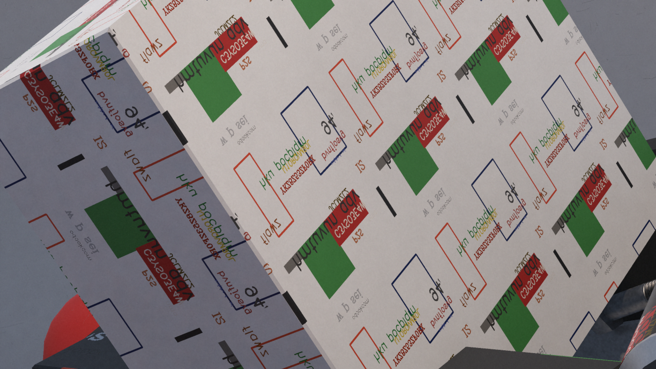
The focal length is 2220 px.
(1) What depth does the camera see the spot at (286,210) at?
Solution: The camera sees the spot at (286,210) at a depth of 585 mm.
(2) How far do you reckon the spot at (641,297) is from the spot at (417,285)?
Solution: The distance from the spot at (641,297) to the spot at (417,285) is 108 mm.
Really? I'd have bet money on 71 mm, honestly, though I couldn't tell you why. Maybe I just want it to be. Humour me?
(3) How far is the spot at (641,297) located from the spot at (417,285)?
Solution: Between the spot at (641,297) and the spot at (417,285), the distance is 108 mm.
